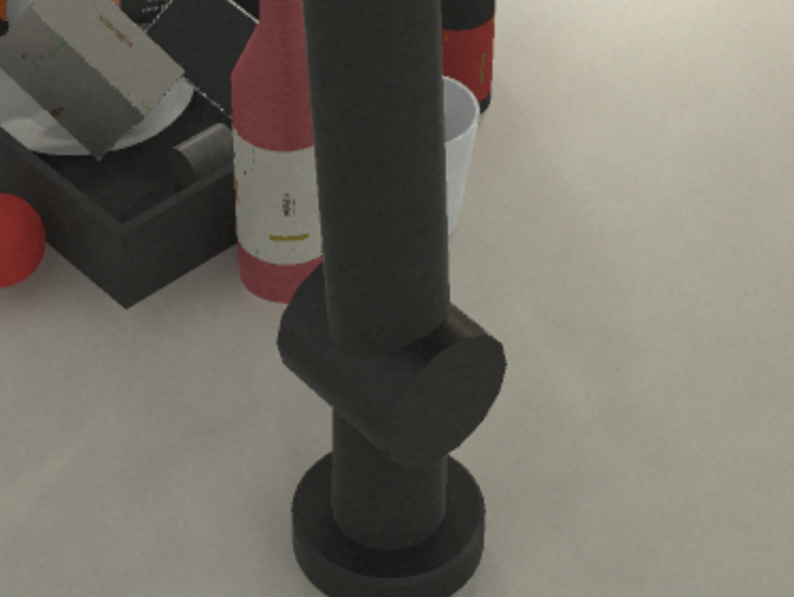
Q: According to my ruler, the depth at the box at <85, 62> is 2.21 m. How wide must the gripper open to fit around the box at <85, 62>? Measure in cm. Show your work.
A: Depth ~ 221.0 cm, as given
Edge pixels: (27, 7), (143, 117)
Size in the image = sqrt((143 - 27)**2 + (117 - 7)**2) = 160 px
Focal length ~ 2370 px
Physical size = depth * size in the image / focal length = 221.0 * 160 / 2370 = 14.9 cm
